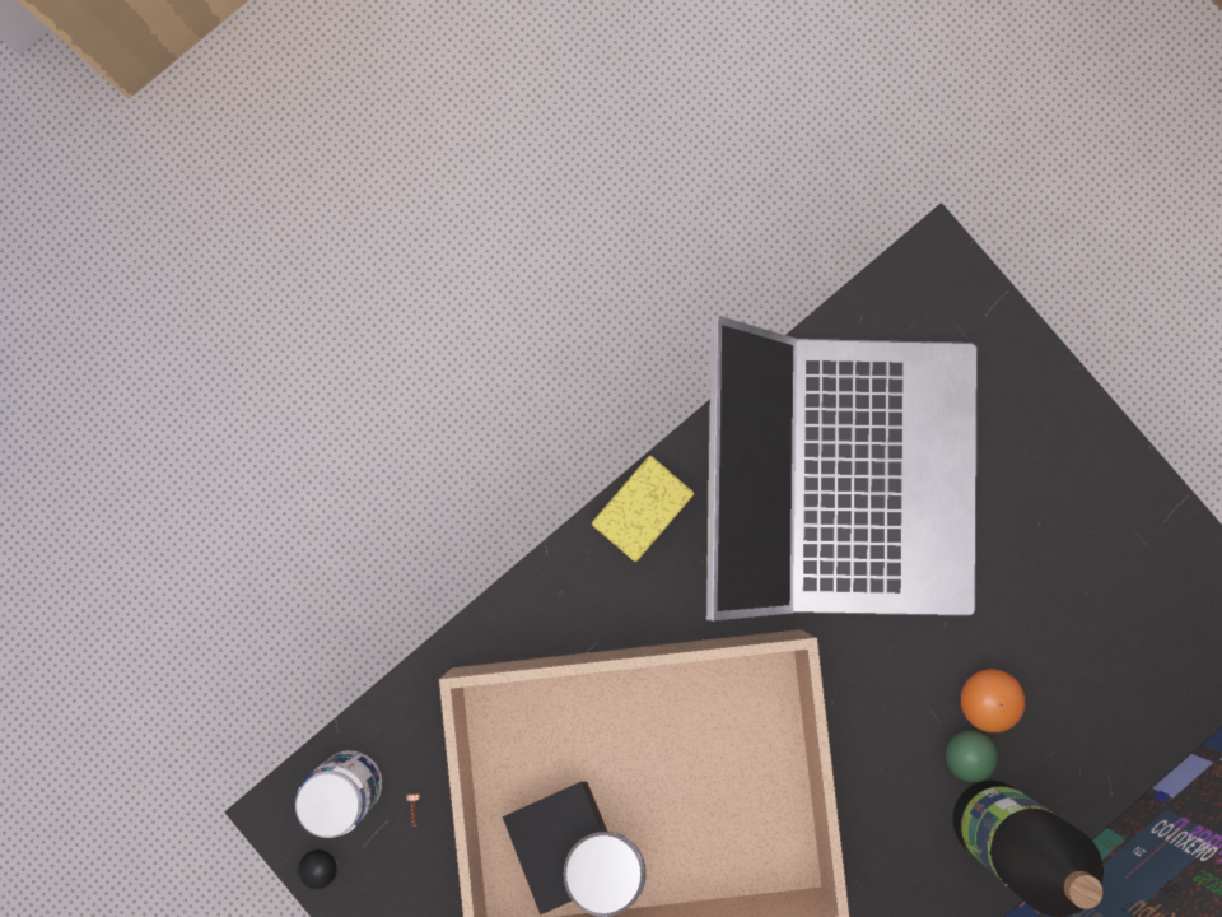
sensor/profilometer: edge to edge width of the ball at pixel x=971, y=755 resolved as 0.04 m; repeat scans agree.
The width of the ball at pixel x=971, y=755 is 0.04 m.
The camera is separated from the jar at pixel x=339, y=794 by 1.05 m.
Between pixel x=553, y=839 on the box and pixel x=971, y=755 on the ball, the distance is 0.34 m.
